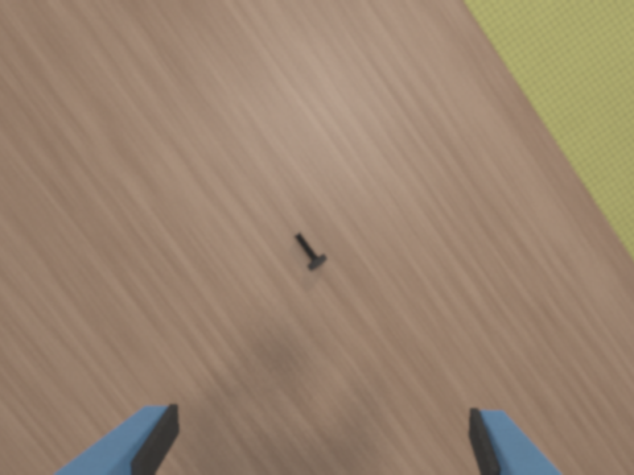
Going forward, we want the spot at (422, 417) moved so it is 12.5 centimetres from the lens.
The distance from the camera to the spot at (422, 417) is 40.7 centimetres.
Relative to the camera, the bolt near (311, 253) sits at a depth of 39 centimetres.
